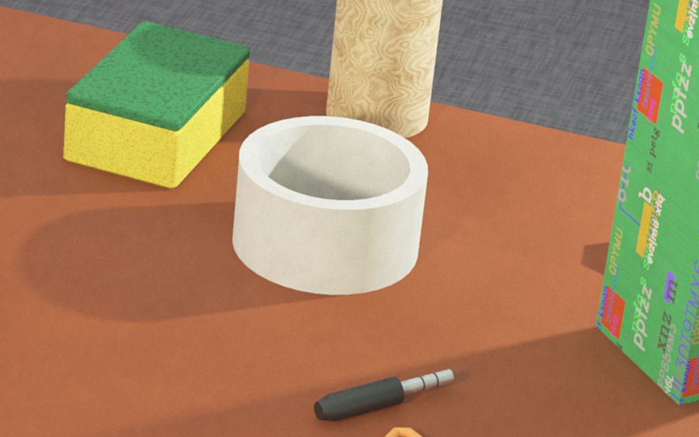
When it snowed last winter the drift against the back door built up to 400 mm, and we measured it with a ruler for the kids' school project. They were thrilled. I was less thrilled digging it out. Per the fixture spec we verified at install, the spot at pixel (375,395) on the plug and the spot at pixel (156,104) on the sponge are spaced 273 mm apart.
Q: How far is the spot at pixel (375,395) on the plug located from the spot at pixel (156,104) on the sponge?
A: 273 mm
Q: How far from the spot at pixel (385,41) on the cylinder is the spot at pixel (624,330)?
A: 262 mm
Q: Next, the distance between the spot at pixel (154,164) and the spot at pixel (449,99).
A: 1708 mm
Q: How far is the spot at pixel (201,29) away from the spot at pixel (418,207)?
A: 1889 mm
